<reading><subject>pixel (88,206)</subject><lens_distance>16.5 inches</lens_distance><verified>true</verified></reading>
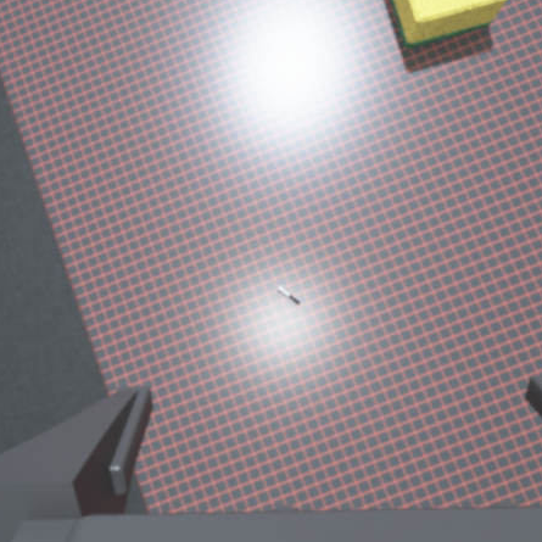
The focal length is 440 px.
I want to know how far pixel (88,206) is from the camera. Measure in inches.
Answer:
16.5 inches
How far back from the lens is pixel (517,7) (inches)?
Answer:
17.2 inches
